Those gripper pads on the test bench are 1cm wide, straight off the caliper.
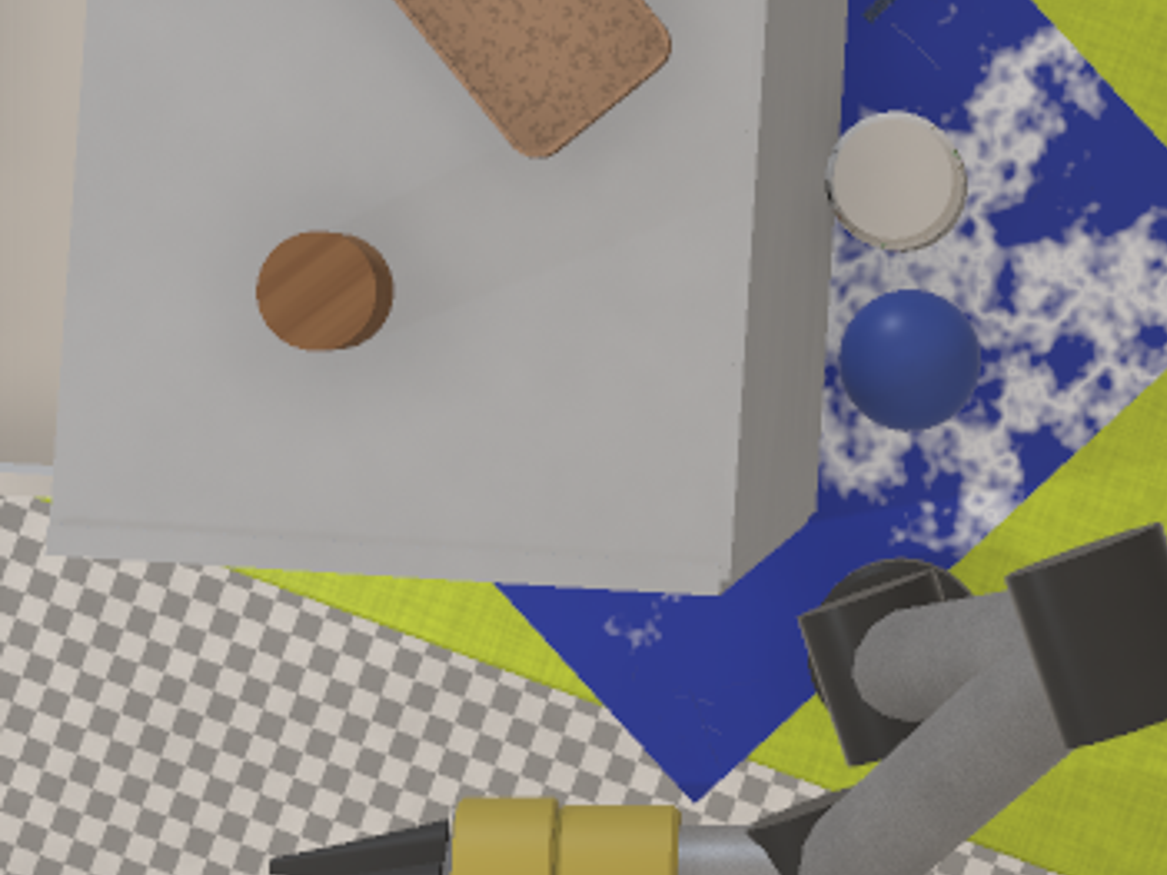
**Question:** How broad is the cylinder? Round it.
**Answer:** ~5cm.

